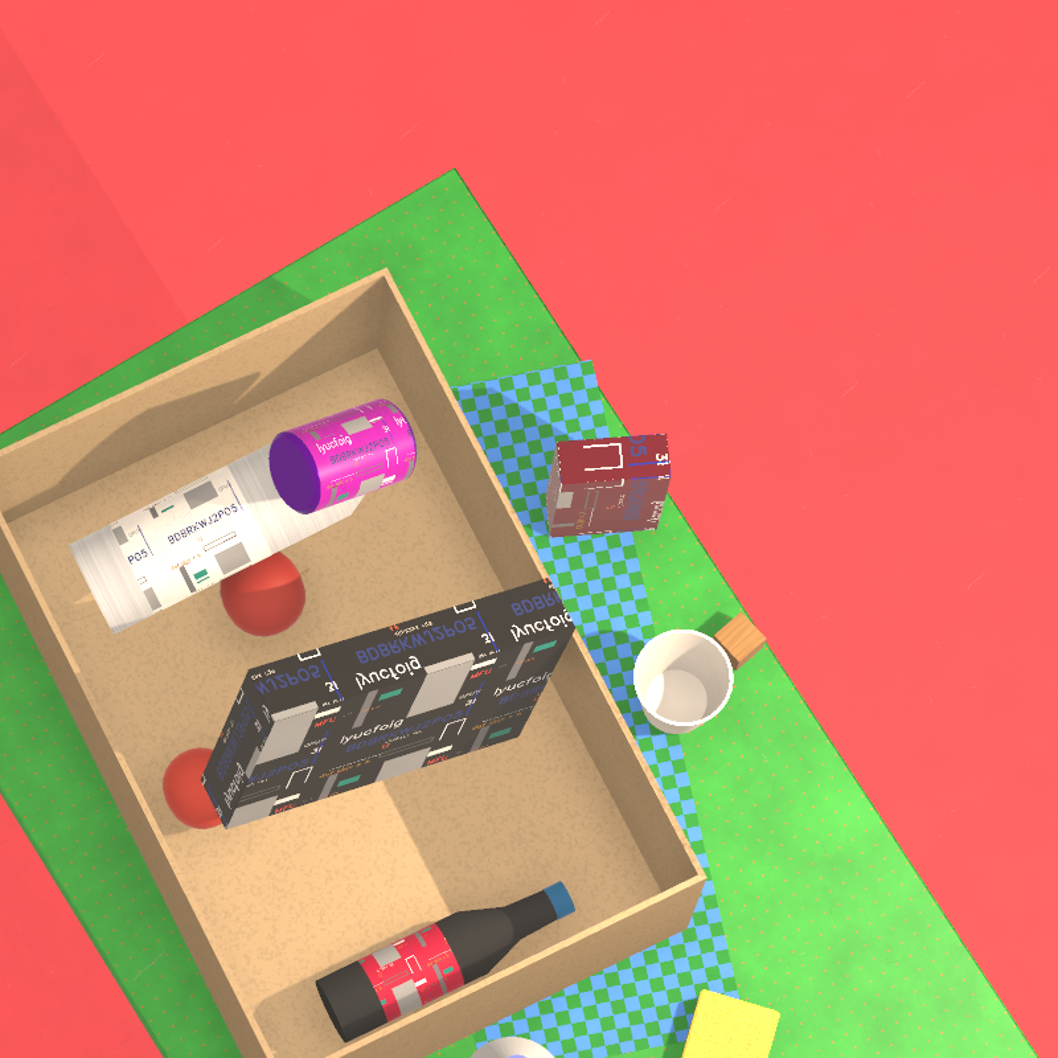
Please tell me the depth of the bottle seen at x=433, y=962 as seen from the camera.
5.13 meters from the camera.

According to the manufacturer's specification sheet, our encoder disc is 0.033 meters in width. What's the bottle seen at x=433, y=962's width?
Maybe 0.06 meters.

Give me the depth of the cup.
It's about 5.26 meters away.

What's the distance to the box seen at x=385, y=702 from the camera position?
The depth is 5 meters.

